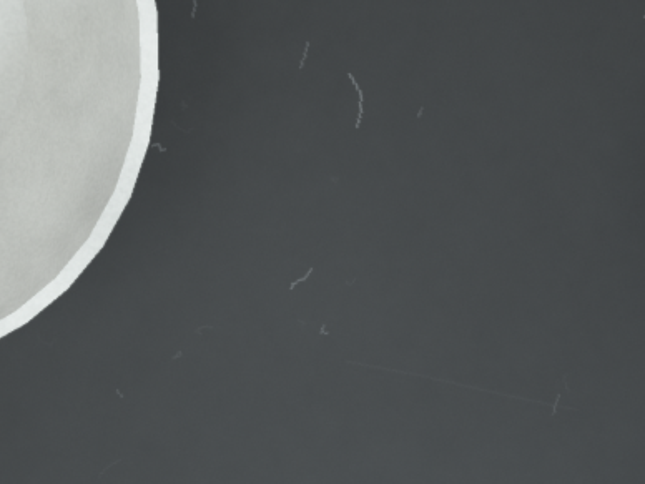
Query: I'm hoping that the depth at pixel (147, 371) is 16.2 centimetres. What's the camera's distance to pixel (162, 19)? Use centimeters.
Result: 17.3 centimetres
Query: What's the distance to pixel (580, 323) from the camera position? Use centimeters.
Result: 21.2 centimetres
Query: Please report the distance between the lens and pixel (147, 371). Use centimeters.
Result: 19.9 centimetres
